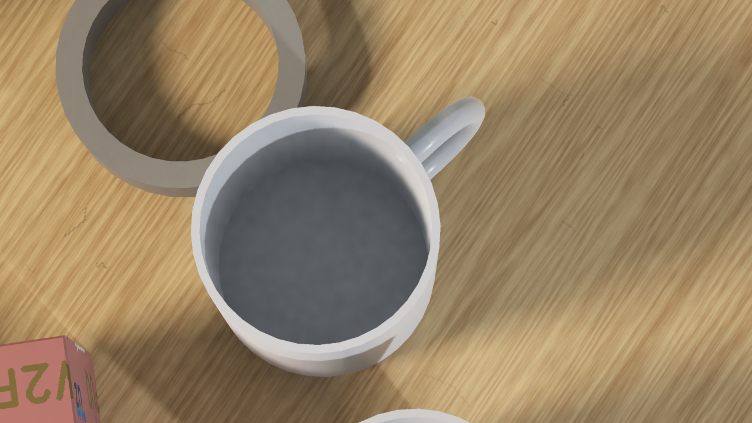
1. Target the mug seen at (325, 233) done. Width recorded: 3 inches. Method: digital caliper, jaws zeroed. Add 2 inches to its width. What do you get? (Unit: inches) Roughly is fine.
5 inches.
